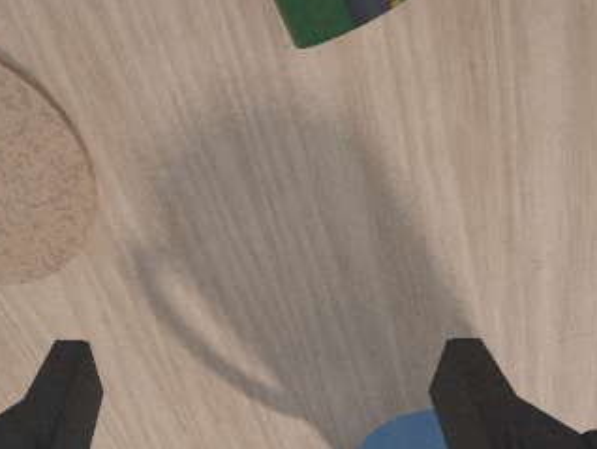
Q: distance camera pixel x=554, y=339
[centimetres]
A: 19.8 centimeters
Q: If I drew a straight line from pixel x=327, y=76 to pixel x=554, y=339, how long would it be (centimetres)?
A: 12.9 centimeters
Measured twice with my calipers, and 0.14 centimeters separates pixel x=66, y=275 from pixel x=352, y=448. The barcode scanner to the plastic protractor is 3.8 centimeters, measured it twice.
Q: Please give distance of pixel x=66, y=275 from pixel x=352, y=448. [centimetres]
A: It looks closer to 14.8 centimeters, so I'd double-check that 0.14 centimeters.
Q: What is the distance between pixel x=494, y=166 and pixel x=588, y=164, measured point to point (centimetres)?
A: 2.7 centimeters
